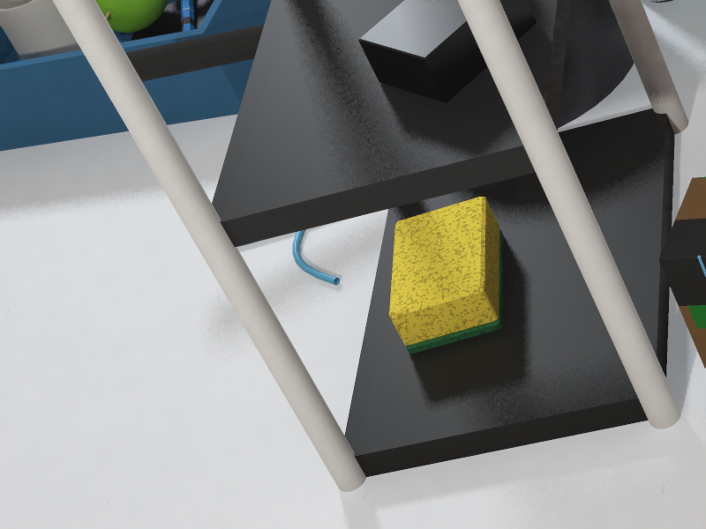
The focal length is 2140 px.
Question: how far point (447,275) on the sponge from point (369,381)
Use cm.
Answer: 7.8

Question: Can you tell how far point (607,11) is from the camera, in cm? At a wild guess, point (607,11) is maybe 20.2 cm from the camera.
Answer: 141.2

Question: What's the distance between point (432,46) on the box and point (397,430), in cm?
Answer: 23.9

